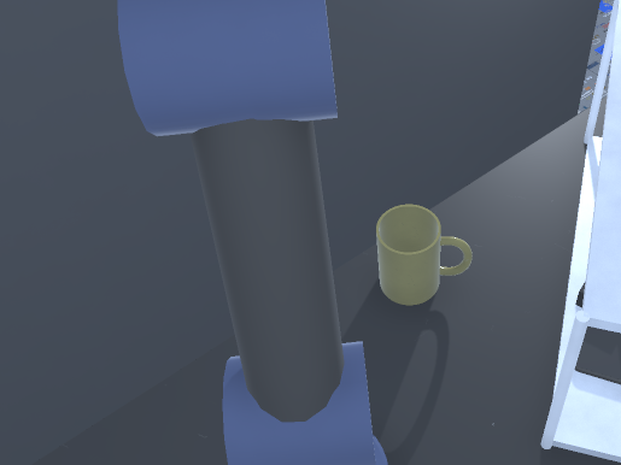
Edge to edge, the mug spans 99 mm.
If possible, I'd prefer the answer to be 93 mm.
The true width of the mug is 99 mm.
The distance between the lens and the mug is 828 mm.
